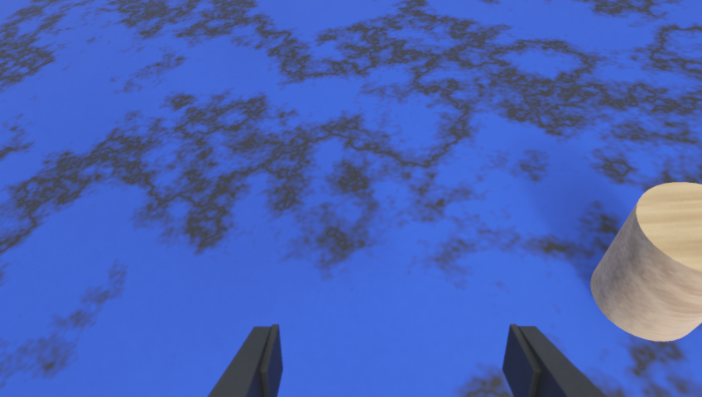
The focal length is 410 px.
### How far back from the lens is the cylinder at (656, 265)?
17 cm.

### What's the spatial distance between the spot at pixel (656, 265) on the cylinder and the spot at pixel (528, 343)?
10.7 cm.

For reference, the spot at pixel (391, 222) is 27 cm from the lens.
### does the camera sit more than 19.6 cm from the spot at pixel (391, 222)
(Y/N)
Y.

